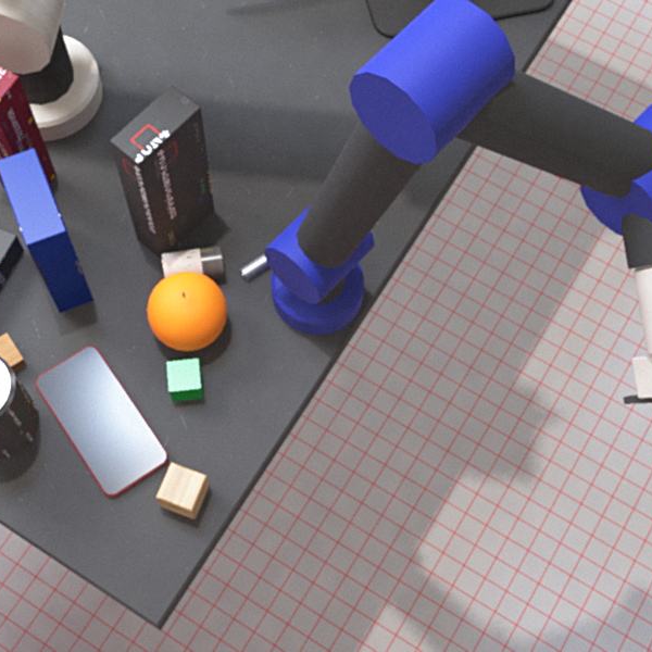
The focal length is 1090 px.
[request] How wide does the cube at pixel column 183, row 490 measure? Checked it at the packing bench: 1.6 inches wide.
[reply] 1.6 inches
